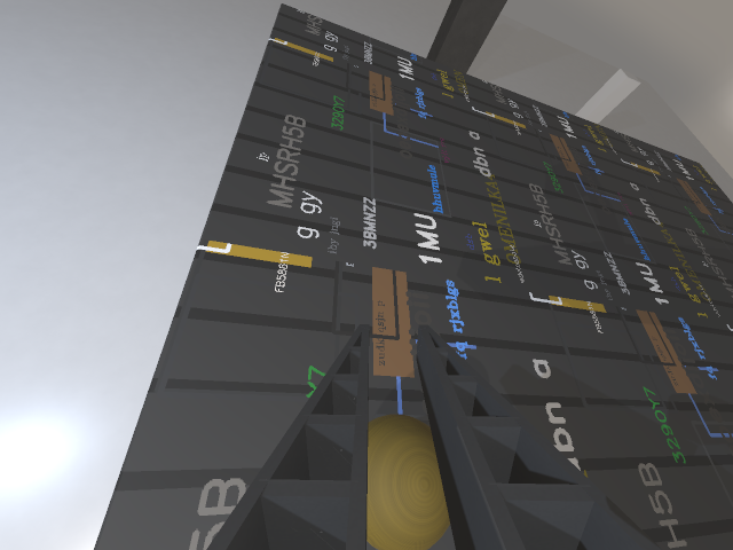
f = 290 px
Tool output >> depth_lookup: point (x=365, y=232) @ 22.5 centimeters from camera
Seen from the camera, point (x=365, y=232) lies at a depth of 22.5 centimeters.
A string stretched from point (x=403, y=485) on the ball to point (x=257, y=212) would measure 17.9 centimeters.
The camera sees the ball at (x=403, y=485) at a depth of 10.8 centimeters.
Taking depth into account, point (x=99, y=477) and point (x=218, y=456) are 60.3 centimeters apart.
